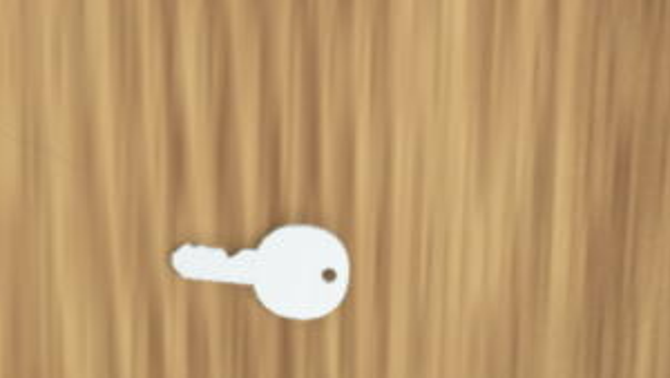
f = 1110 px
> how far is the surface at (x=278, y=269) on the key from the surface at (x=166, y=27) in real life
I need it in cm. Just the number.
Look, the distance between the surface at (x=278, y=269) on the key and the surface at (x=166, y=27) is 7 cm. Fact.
7
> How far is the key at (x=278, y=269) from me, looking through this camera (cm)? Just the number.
29.8
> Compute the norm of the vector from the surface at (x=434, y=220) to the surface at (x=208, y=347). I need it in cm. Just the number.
7
